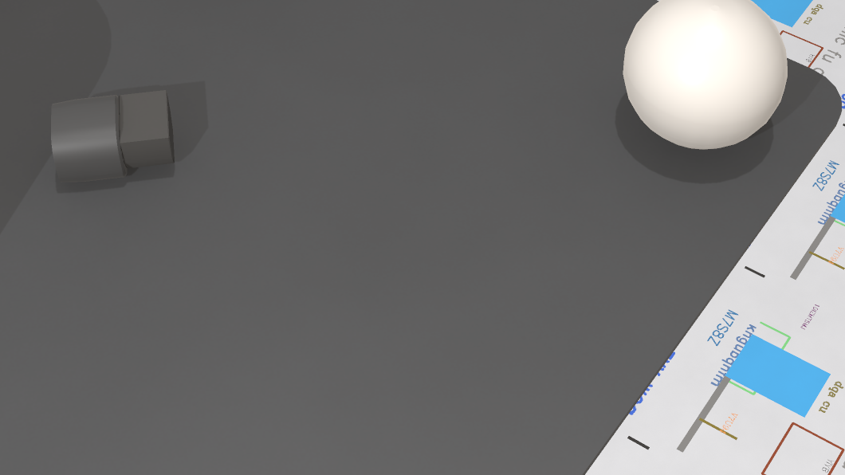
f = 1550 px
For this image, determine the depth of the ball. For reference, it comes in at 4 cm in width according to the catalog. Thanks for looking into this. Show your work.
Actual size = 4.0 cm (as stated)
Edges: (647, 126), (762, 11)
Size in pixels = √((762 − 647)² + (126 − 11)²) = 163 px
Distance from the camera = focal length × actual size ÷ size in pixels = 1550 × 4.0 ÷ 163 = 38.0 cm
